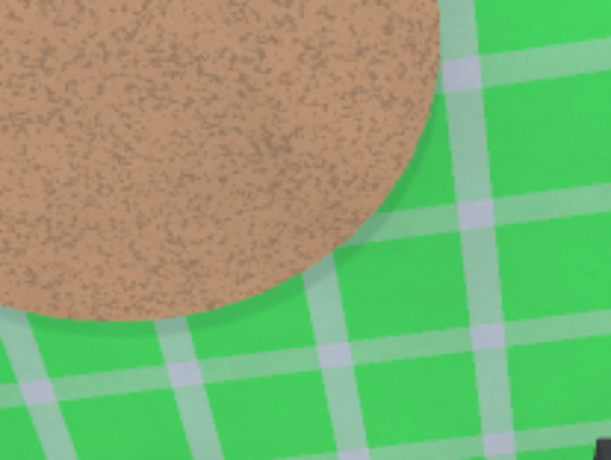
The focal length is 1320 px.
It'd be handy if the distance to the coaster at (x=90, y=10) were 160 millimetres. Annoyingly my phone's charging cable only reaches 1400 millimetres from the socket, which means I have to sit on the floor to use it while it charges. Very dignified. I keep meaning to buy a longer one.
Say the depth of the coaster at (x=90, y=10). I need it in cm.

Roughly 18.8 cm.

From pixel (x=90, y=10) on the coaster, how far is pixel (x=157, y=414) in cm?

It's about 8.6 cm.

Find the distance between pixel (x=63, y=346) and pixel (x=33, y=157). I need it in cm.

They're about 4.3 cm apart.

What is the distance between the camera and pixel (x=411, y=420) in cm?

Around 24.6 cm.

